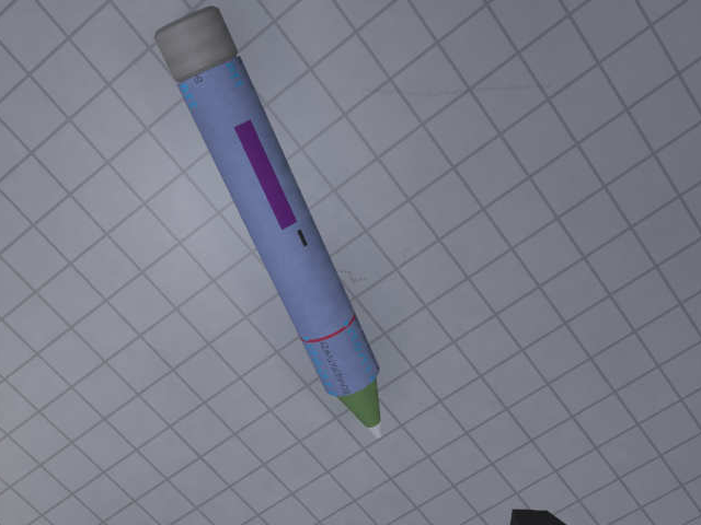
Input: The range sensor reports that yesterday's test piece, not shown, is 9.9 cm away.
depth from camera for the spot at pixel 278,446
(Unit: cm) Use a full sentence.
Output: Along the camera's viewing axis, the spot at pixel 278,446 is 20 cm out.
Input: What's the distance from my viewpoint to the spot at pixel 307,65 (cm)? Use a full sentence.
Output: Relative to the camera, the spot at pixel 307,65 sits at a depth of 16.1 cm.
